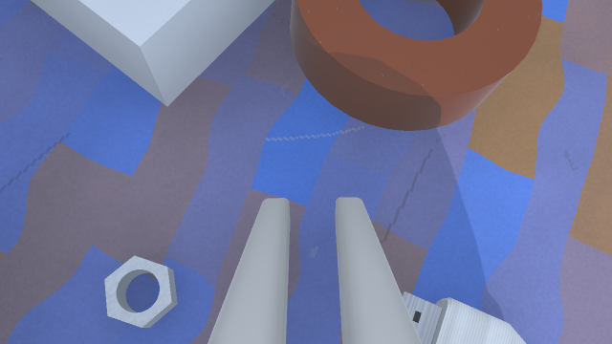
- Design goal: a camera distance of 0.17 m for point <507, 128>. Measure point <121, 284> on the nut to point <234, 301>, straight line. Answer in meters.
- 0.03 m
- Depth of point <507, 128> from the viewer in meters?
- 0.12 m
